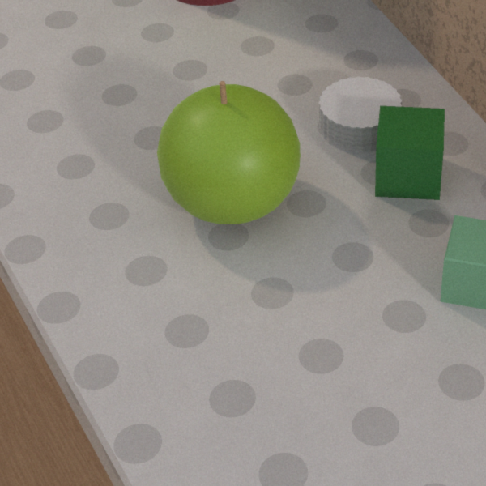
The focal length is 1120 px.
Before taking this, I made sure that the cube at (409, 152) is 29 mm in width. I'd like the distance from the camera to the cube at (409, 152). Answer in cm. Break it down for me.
True size ≈ 2.9 cm (your figure)
Edge pixels: (376, 151), (442, 154)
Apparent size = √((442 - 376)² + (154 - 151)²) = 66 px
Distance from the camera = focal length × true size / apparent size = 1120 × 2.9 / 66 = 49.2 cm
